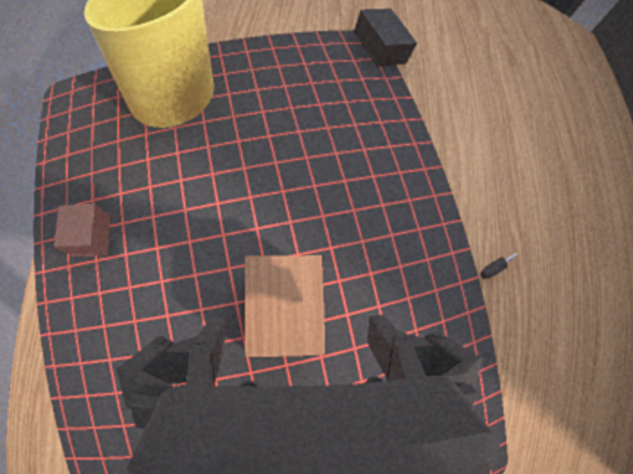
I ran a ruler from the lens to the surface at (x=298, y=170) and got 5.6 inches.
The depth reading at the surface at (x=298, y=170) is 5.6 inches.
